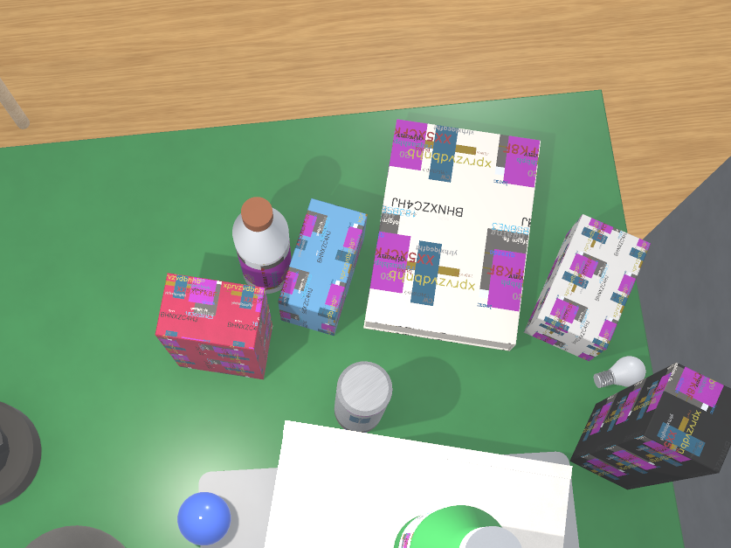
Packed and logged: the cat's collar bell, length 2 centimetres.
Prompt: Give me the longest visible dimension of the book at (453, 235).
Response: 24.5 centimetres.

